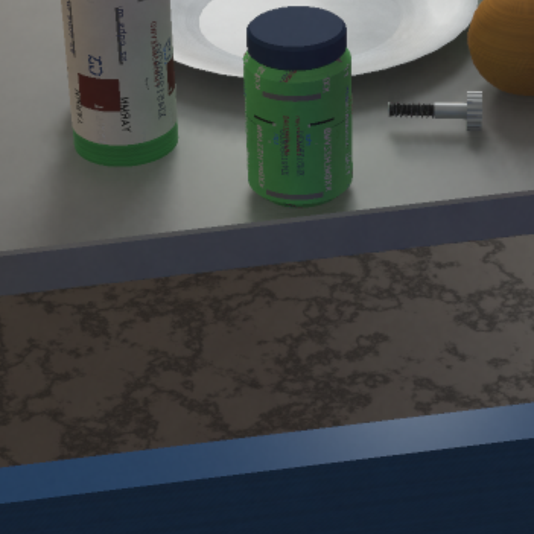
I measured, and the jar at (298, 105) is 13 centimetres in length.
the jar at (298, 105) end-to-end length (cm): 13
